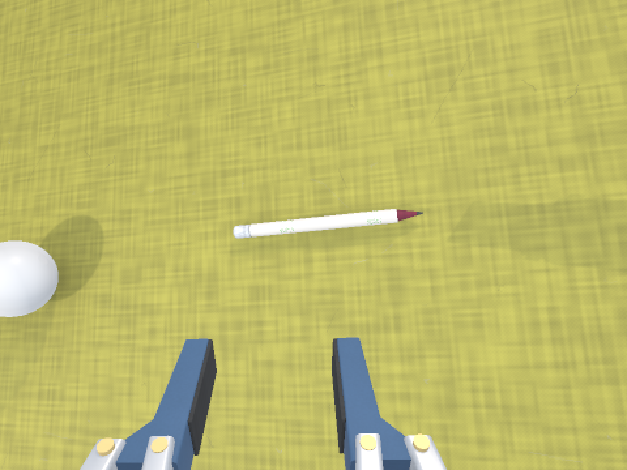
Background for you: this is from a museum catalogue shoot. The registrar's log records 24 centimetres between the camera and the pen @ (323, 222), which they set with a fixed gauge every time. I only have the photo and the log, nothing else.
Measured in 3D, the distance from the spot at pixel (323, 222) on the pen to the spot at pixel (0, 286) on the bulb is 19.5 centimetres.
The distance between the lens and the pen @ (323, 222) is 24 centimetres.
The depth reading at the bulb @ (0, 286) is 24.3 centimetres.
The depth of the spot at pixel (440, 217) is 23.3 centimetres.
